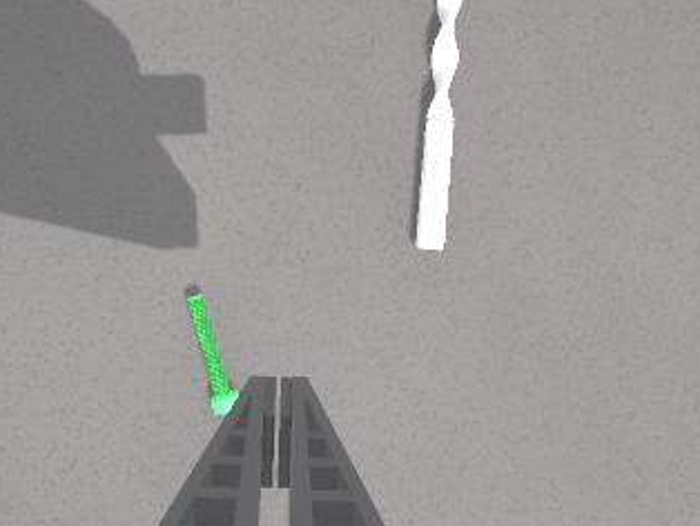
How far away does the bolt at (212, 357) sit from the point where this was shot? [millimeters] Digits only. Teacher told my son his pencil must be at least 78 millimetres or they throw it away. 198
